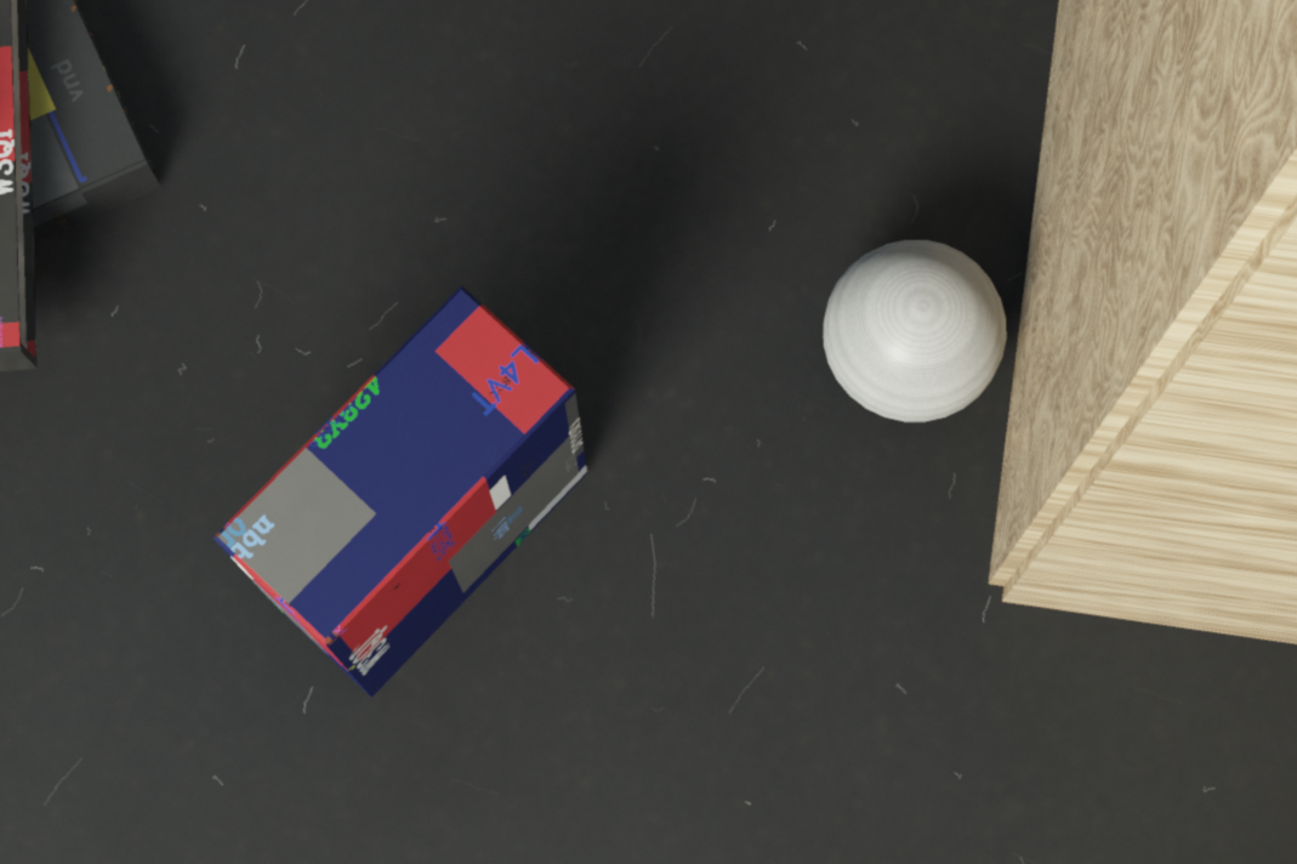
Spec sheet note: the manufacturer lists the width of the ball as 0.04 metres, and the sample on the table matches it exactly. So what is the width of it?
I'll go with the given 0.04 metres.
